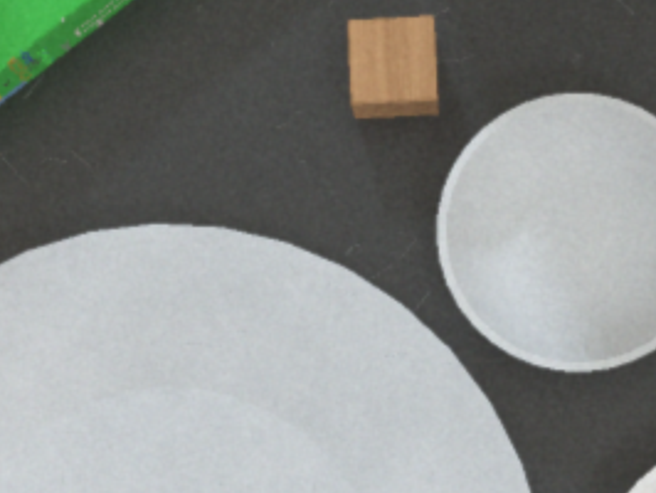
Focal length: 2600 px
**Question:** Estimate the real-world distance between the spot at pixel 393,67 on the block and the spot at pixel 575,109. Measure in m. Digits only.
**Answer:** 0.066

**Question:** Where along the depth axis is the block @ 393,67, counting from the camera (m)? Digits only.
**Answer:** 0.914

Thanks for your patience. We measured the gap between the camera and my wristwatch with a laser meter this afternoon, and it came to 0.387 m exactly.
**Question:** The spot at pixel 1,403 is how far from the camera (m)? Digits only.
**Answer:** 0.93

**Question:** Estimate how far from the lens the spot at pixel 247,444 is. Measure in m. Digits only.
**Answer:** 0.928

